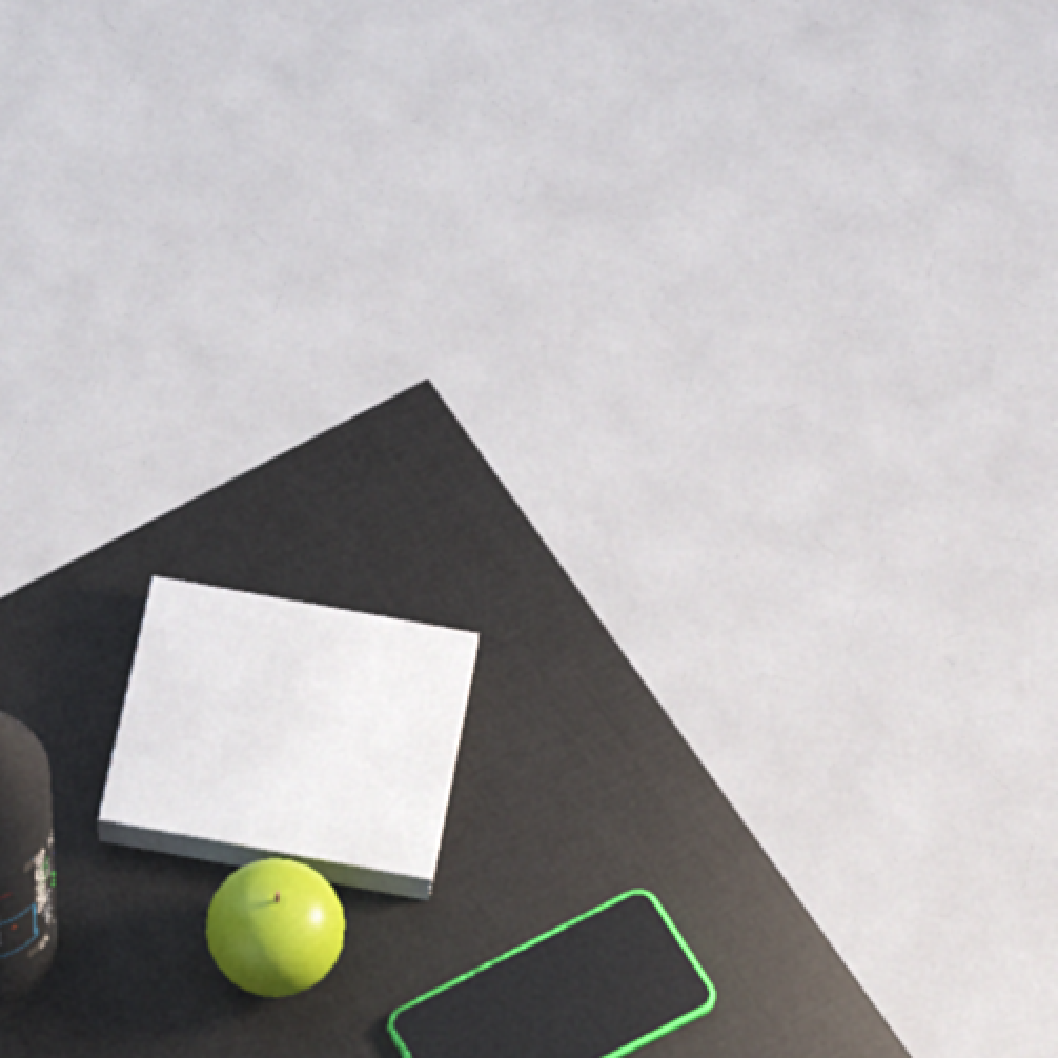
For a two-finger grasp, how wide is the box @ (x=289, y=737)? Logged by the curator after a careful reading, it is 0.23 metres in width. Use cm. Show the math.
True size ≈ 23.0 cm (your figure)
Answer: 23.0 cm
